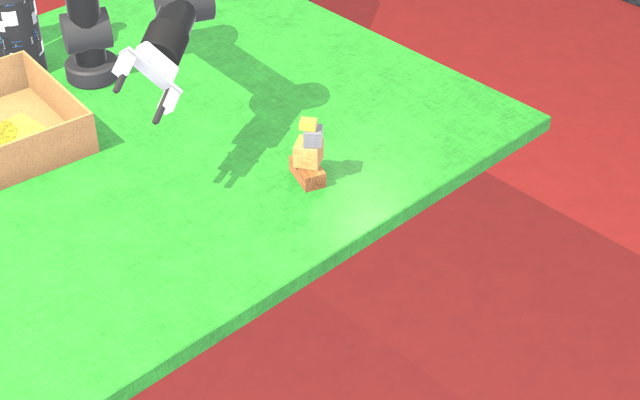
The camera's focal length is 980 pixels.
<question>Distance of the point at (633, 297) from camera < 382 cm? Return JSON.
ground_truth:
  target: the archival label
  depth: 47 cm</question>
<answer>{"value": true}</answer>
